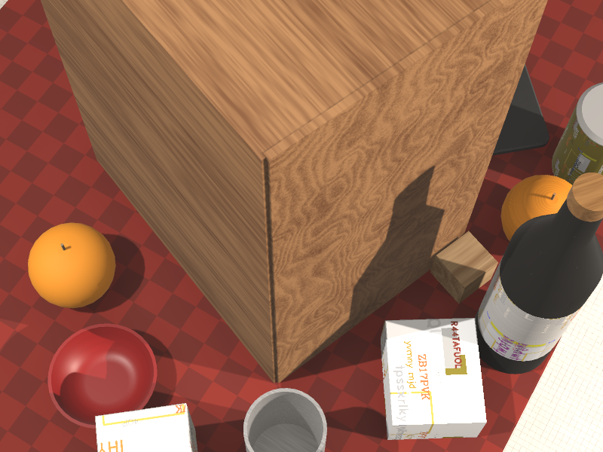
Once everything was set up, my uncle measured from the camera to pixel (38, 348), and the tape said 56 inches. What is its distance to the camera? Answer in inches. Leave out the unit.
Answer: 56
